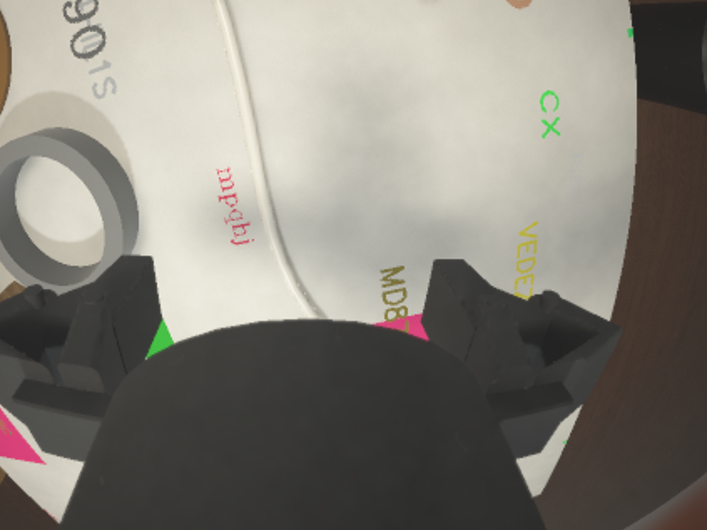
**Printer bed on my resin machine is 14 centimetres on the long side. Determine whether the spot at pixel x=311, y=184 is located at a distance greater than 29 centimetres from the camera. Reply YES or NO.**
NO

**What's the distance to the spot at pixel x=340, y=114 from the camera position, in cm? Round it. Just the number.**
18

